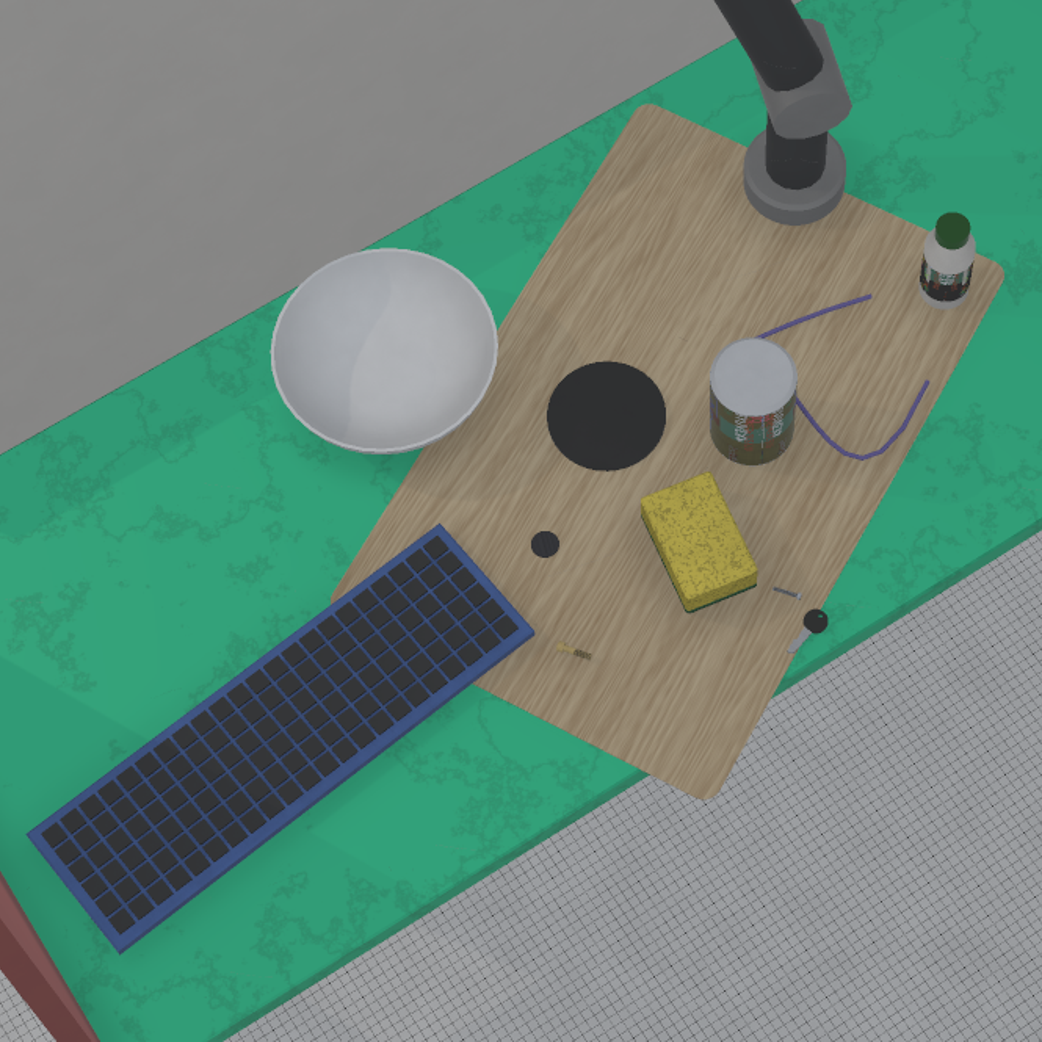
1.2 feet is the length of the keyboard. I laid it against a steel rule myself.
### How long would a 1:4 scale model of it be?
It works out to 0.3 feet.

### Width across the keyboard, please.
0.4 feet wide.

